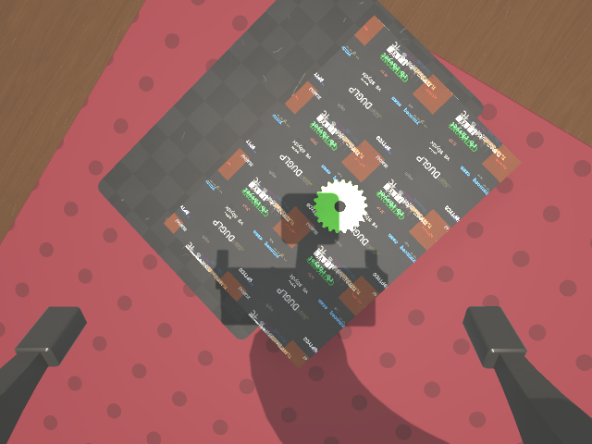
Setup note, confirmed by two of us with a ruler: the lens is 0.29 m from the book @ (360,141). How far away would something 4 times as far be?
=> It works out to 1.16 m.
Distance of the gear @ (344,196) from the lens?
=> 0.283 m from the camera.
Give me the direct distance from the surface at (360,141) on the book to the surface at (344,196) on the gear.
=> Straight line: 0.047 m.
